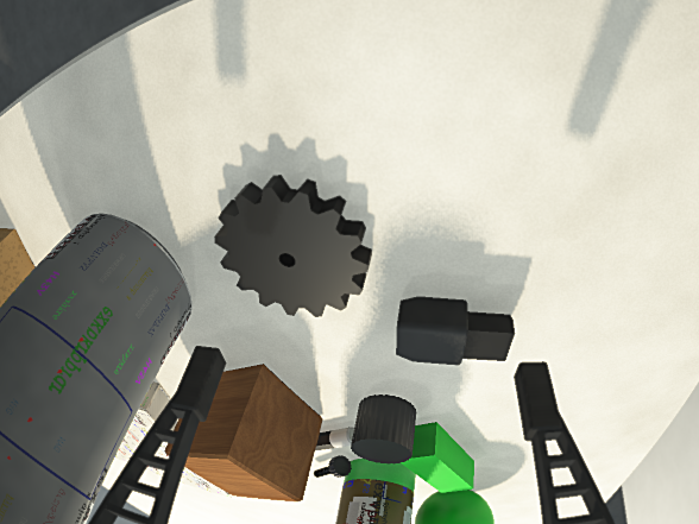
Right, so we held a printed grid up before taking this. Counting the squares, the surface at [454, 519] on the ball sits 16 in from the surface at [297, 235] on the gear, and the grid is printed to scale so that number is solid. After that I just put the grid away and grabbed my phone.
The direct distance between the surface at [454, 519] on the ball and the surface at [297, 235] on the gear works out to 16 in.
